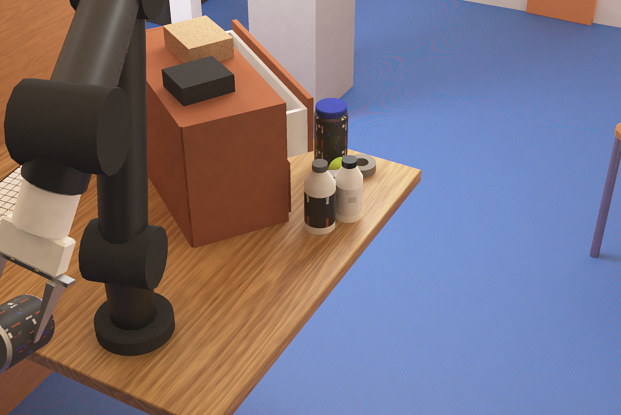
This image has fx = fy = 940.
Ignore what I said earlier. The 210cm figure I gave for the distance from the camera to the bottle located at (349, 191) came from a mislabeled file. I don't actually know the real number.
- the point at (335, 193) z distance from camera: 181.5cm.
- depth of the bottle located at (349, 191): 182.7cm.
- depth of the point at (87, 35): 118cm.
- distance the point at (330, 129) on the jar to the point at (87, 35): 84.7cm.
